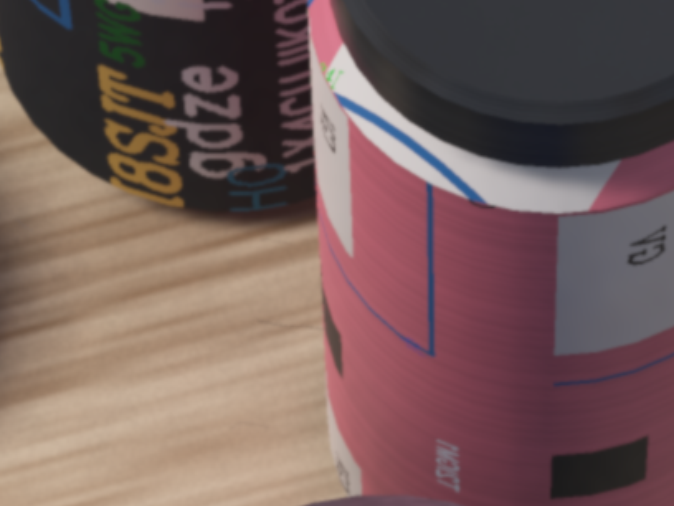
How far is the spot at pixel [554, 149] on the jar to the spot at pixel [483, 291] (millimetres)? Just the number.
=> 37
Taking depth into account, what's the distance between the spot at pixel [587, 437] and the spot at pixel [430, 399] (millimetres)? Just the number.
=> 22
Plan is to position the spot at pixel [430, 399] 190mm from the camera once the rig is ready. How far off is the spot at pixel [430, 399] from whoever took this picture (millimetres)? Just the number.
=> 774
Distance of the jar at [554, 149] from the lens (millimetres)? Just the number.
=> 709
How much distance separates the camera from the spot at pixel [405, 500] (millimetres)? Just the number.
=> 706
